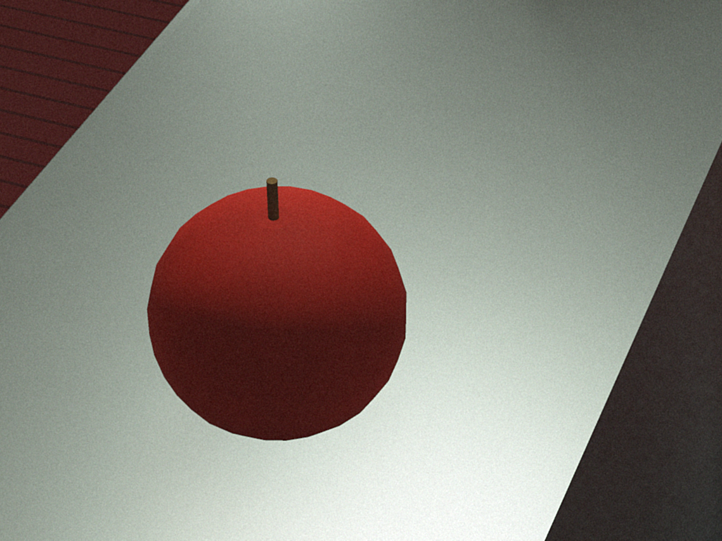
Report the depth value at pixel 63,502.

About 49.1 centimeters

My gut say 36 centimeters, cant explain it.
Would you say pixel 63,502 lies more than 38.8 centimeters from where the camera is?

Yes

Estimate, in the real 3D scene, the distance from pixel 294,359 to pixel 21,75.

About 263.2 centimeters

